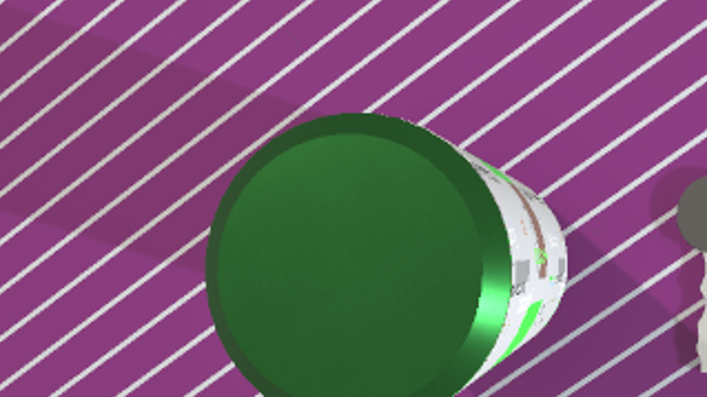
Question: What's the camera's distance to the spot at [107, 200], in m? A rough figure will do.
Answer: That's 0.33 m.

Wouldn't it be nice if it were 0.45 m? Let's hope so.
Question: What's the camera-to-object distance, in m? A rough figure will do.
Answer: Somewhere near 0.33 m.

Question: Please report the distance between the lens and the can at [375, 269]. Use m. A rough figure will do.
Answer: Around 0.17 m.

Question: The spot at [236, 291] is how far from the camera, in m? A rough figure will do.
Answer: Approximately 0.18 m.

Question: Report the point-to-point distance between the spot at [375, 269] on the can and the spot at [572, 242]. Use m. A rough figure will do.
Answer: ~0.14 m

